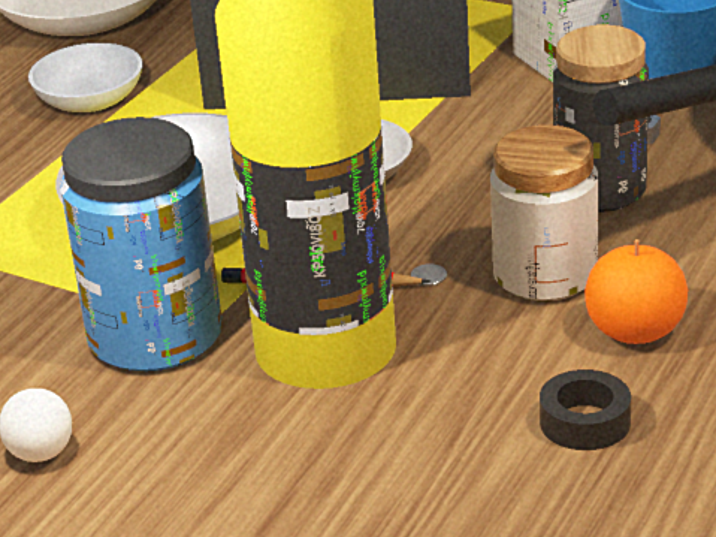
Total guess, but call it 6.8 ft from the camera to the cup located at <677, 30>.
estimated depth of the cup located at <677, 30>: 4.7 ft.
